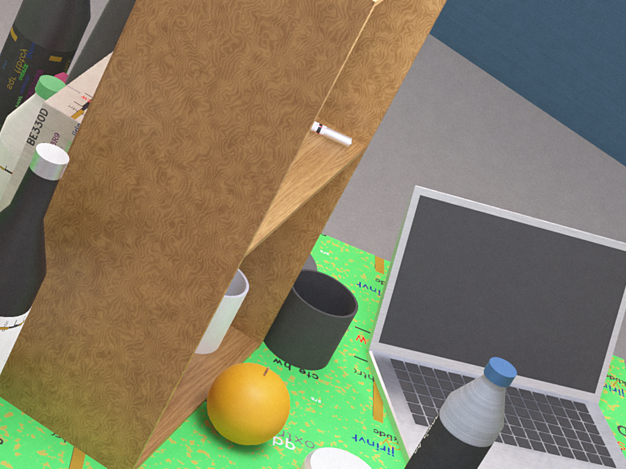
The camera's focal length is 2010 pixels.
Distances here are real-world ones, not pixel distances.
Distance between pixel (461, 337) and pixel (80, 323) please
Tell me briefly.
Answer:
Just about 2 feet.
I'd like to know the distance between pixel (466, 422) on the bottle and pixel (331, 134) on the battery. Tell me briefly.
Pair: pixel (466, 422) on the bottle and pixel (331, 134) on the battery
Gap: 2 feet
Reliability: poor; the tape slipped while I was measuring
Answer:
approx 1 foot
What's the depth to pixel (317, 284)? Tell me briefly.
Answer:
It's roughly 7 feet from the lens.
